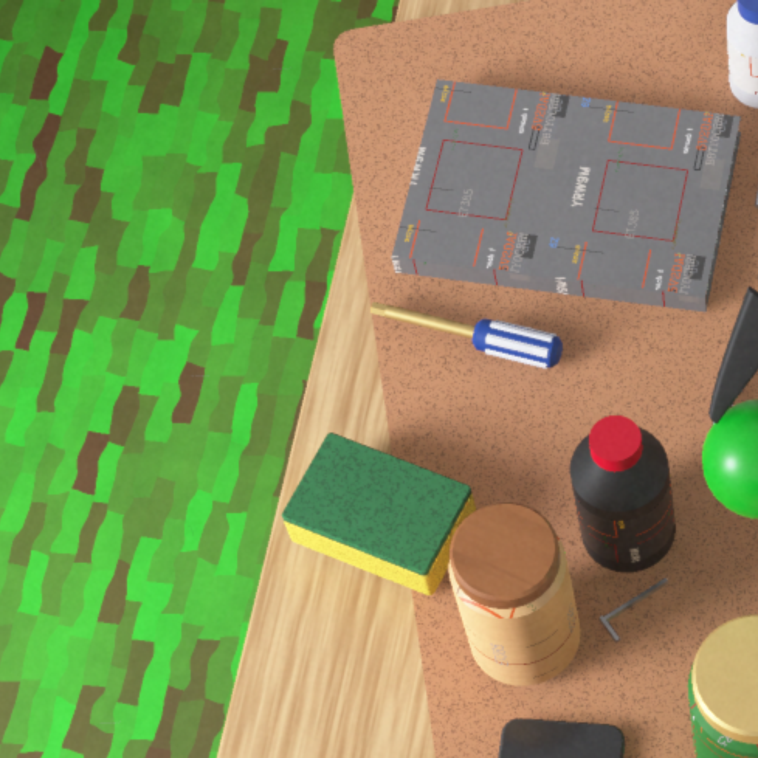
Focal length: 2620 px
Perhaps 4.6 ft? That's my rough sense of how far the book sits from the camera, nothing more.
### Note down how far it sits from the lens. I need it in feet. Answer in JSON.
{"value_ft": 5.6}

